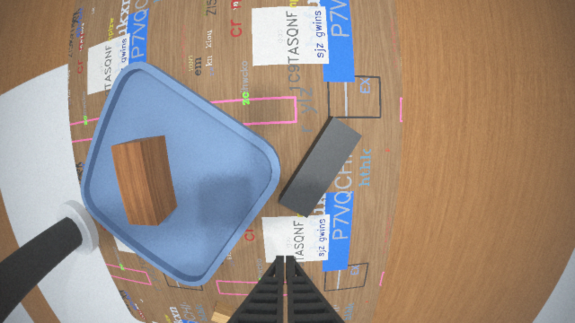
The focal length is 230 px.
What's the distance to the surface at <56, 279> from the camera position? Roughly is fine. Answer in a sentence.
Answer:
It's 0.3 m away.
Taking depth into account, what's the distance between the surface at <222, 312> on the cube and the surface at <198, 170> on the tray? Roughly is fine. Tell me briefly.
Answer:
Roughly 0.2 m.
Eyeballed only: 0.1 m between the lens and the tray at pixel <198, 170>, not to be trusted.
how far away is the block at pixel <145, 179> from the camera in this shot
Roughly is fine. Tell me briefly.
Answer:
About 0.19 m.
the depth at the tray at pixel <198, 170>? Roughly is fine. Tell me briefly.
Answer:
Estimated at 0.24 m.
